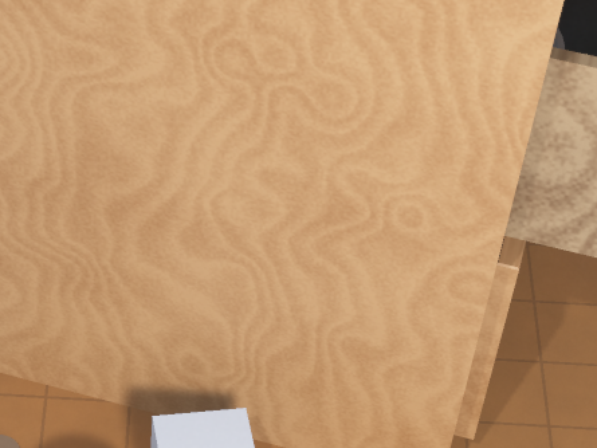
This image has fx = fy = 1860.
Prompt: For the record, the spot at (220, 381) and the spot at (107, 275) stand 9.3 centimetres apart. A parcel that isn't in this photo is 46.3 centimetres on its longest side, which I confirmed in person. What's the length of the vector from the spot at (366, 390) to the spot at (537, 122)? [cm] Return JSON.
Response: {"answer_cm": 19.9}

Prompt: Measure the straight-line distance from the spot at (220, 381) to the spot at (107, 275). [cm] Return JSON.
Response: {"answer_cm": 9.3}

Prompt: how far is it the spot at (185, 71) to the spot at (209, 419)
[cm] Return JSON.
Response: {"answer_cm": 21.7}

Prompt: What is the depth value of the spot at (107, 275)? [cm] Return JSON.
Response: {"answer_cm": 100.3}

